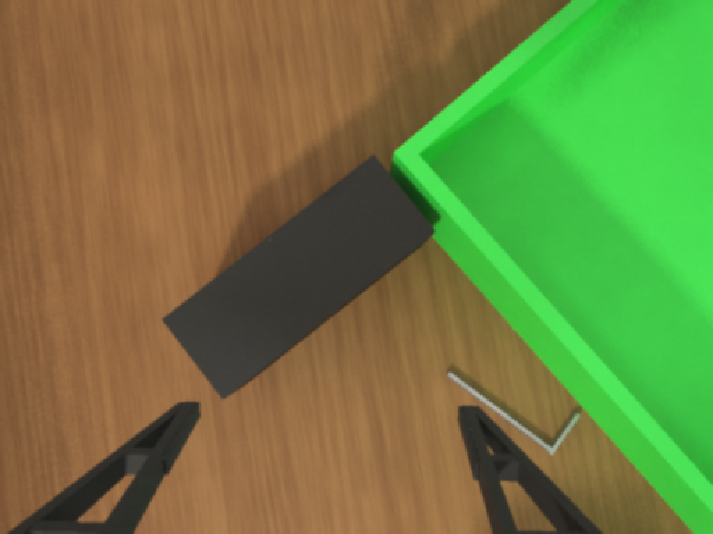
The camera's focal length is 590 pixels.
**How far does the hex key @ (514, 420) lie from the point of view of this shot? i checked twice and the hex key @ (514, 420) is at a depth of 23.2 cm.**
23.2 cm

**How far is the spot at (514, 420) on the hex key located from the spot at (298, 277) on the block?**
roughly 10.5 cm

